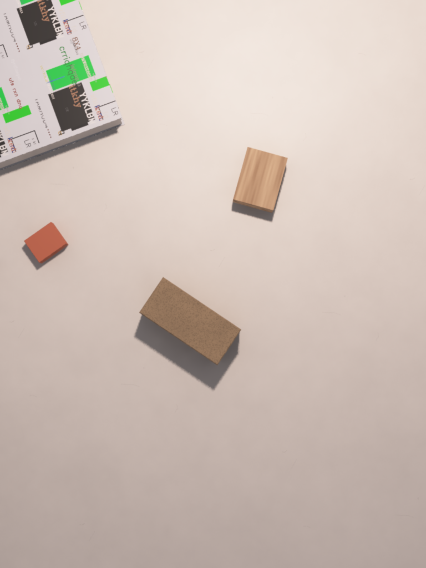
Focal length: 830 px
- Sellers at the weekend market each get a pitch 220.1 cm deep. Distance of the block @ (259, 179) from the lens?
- approximately 74.9 cm
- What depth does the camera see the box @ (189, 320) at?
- approximately 72.7 cm
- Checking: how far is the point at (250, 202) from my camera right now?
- approximately 74.8 cm
